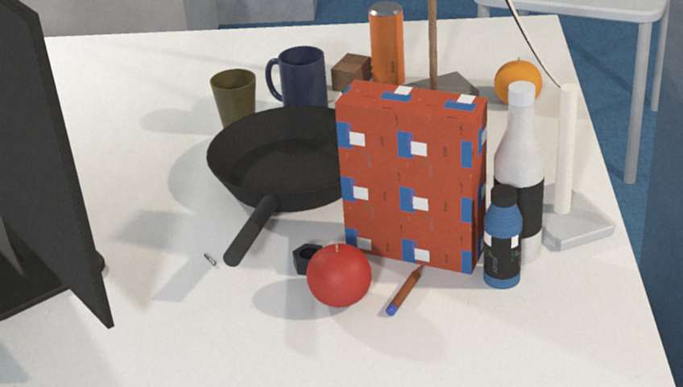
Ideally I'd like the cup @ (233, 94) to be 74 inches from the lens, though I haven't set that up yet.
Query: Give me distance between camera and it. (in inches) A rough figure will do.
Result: 61
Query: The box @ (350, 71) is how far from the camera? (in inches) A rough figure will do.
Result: 65
